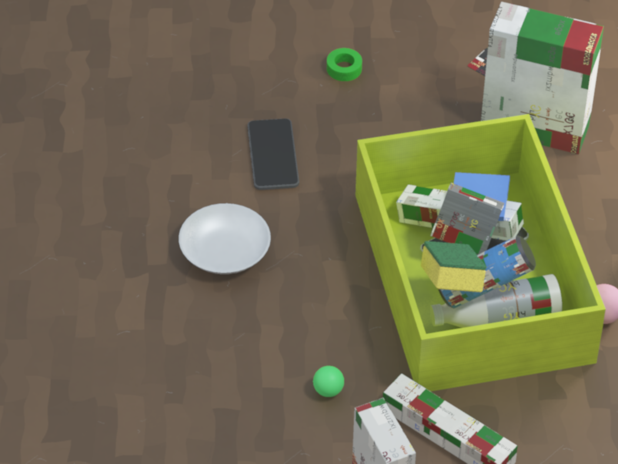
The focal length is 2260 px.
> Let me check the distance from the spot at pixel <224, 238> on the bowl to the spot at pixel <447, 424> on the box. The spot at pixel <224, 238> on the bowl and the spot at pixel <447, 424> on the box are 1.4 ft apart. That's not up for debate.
1.4 ft
